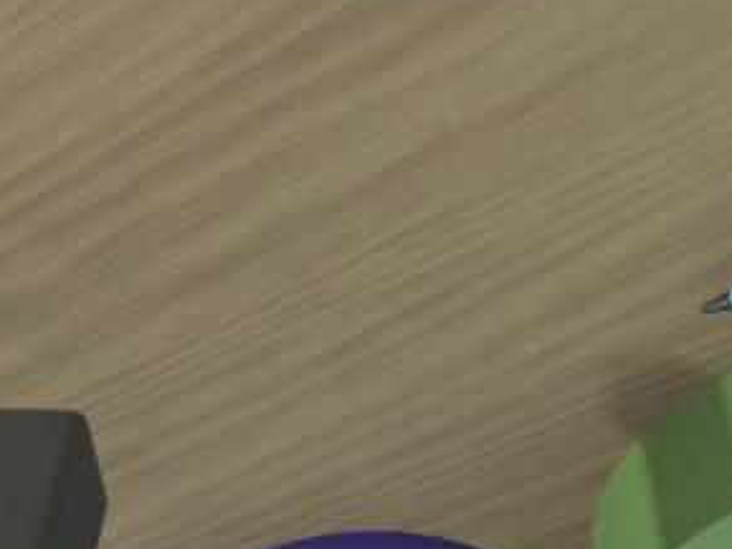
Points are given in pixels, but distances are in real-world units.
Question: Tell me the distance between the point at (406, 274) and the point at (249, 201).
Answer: 2.6 centimeters

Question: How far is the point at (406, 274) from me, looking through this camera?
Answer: 16.9 centimeters

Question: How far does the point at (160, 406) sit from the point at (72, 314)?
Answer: 2.4 centimeters

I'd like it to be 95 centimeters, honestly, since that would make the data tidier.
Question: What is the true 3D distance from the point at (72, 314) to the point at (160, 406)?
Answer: 2.4 centimeters

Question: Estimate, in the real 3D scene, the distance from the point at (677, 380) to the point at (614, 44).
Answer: 6.5 centimeters

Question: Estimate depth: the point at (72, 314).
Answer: 17.6 centimeters

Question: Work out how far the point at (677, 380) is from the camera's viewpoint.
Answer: 18.3 centimeters

